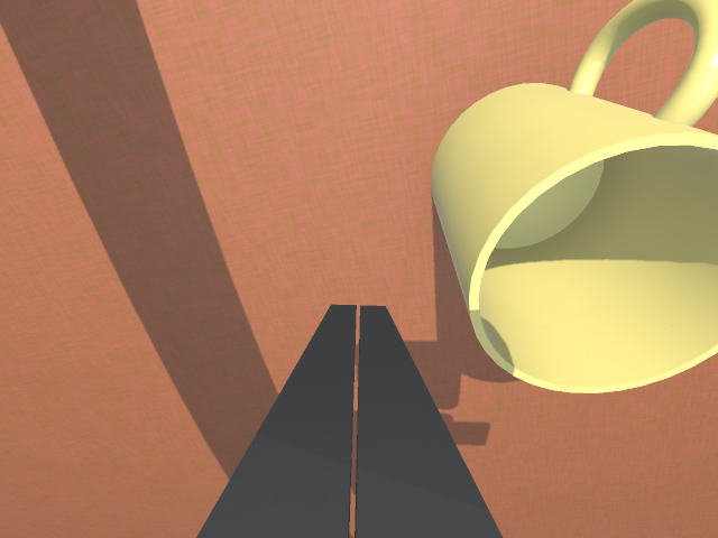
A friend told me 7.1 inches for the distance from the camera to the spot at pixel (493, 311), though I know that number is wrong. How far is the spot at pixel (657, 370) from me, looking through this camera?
Approx. 5.5 inches.
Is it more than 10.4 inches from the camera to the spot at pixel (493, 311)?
No.
